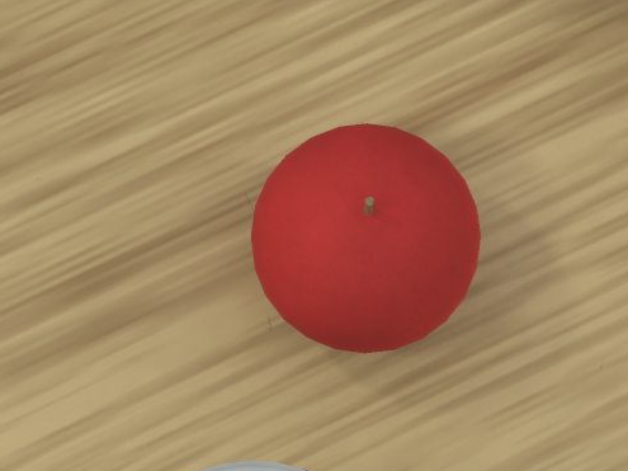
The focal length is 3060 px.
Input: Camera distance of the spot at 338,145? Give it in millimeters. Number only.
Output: 866
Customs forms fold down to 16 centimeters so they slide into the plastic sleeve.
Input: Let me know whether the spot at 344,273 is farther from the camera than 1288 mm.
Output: no
